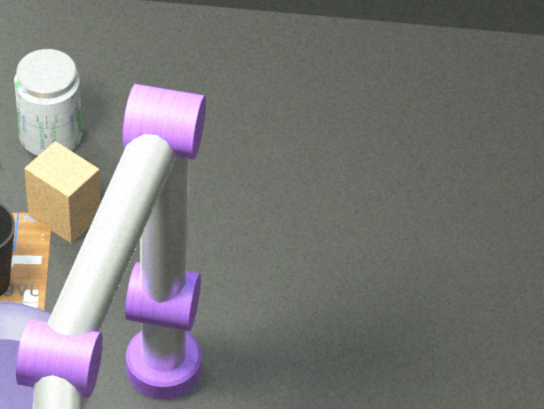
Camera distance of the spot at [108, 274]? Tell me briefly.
Relative to the camera, the spot at [108, 274] sits at a depth of 2.23 meters.
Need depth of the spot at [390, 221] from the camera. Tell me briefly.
The distance between the lens and the spot at [390, 221] is 2.79 meters.
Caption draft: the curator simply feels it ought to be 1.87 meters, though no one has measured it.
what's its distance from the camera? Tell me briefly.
The camera is separated from the spot at [390, 221] by 2.79 meters.
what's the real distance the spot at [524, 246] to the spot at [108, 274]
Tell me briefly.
Taking depth into account, the spot at [524, 246] and the spot at [108, 274] are 0.74 meters apart.
